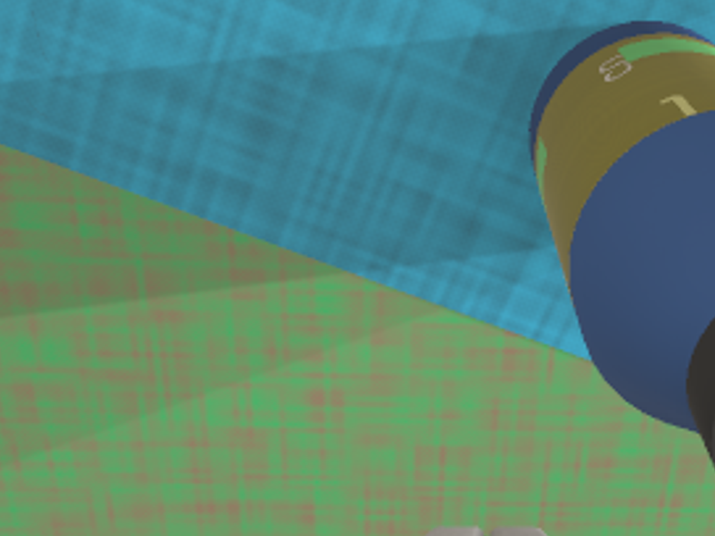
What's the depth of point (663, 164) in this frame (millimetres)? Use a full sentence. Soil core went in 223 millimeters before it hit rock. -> The camera sees point (663, 164) at a depth of 135 millimeters.
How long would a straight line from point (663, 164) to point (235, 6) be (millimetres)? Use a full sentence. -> Taking depth into account, point (663, 164) and point (235, 6) are 115 millimeters apart.
